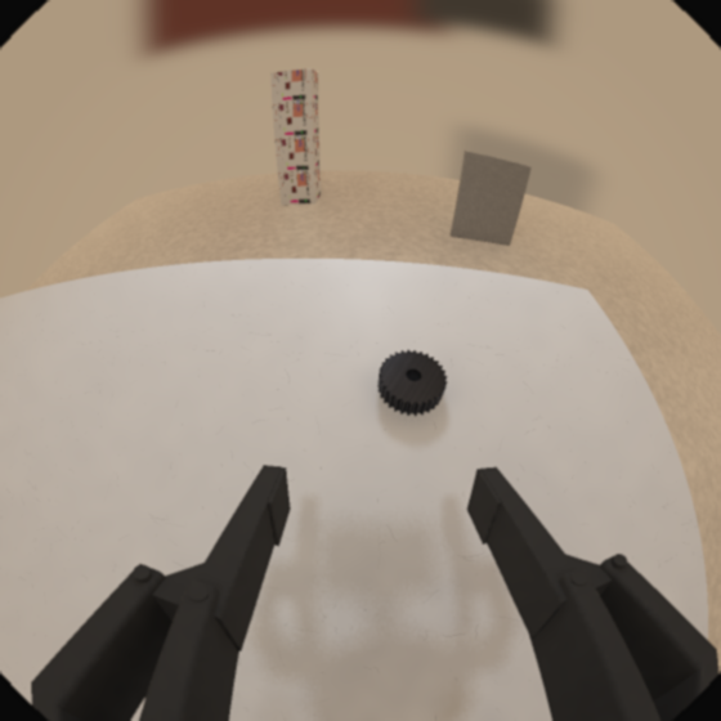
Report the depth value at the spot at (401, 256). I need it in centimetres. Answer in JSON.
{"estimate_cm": 192.5}
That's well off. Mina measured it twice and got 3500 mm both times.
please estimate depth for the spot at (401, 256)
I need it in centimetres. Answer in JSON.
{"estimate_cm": 350}
